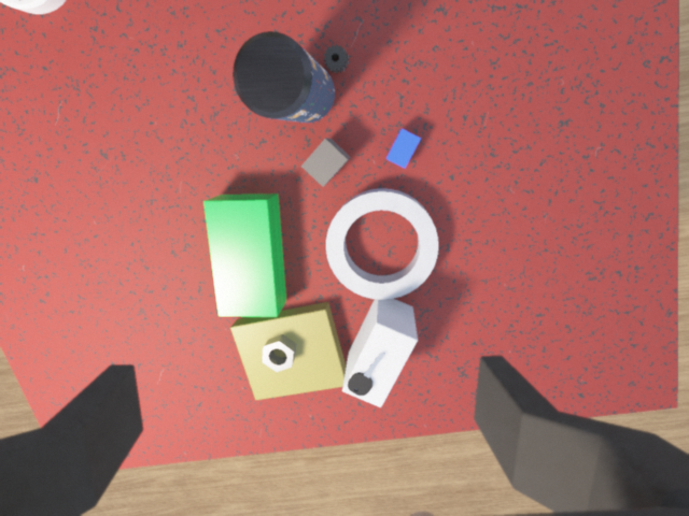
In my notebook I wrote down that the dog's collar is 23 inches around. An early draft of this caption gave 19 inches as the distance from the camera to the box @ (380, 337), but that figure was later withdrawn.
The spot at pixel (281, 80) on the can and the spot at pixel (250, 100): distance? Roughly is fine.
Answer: Approx. 1 inch.
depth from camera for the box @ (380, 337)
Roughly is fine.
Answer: Approx. 15 inches.
